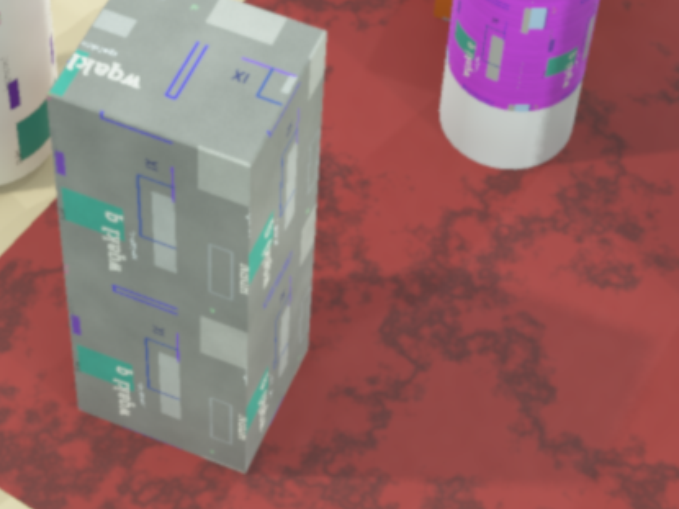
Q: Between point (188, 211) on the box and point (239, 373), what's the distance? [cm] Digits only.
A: 9.2
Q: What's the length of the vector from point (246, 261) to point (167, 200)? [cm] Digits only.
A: 3.4
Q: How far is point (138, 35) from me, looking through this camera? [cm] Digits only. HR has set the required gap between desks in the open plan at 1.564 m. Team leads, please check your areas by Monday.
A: 71.9
